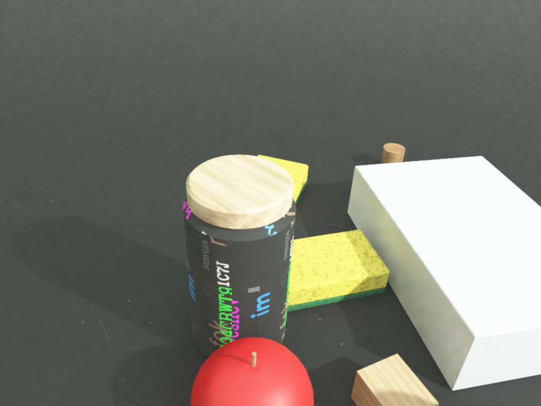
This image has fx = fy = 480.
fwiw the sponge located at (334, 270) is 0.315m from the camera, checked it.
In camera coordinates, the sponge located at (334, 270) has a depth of 0.315m.
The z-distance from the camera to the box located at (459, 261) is 0.288m.
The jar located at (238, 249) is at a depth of 0.222m.
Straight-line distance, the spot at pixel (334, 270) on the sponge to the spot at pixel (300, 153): 0.194m.
